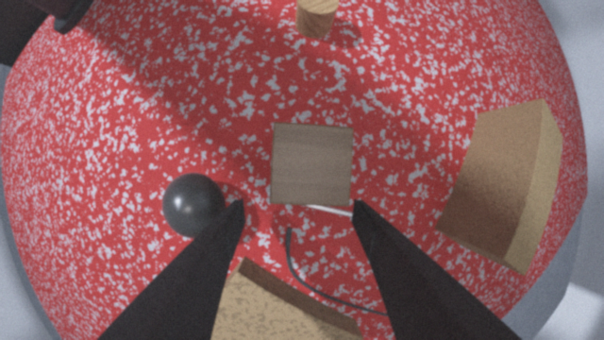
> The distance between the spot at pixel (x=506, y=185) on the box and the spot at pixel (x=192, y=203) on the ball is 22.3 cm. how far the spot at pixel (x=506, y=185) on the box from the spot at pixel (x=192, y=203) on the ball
22.3 cm
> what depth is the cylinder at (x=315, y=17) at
13.4 cm
